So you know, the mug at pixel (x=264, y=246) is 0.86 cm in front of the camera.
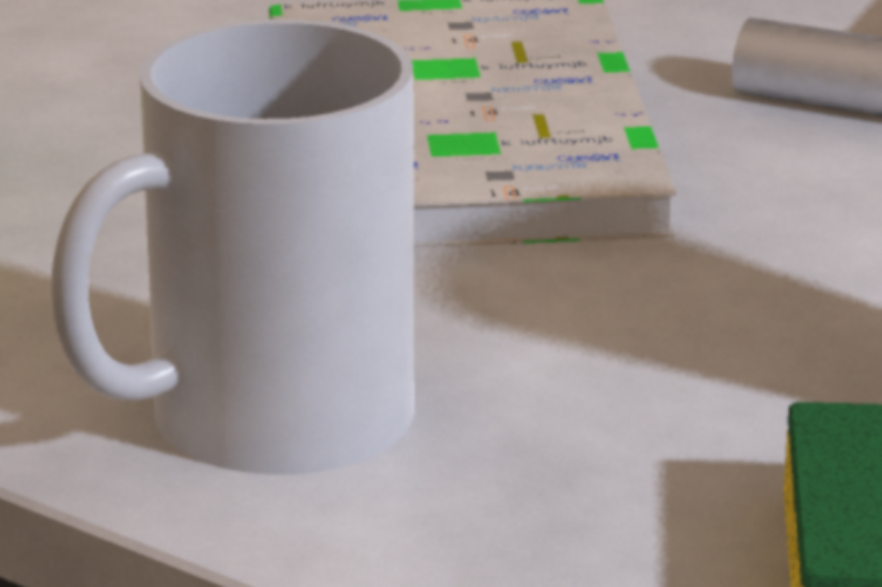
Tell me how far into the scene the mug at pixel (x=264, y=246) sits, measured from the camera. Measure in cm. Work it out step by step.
0.86 cm can't be right, so I'll go by the picture.
Real span ≈ 10.1 cm
Endpoints: (55, 246), (413, 246)
Span in pixels = 413 - 55 = 358 px
Focal length ≈ 3200 px
Depth = focal length * real span / span in pixels = 3200 * 10.1 / 358 = 90.3 cm
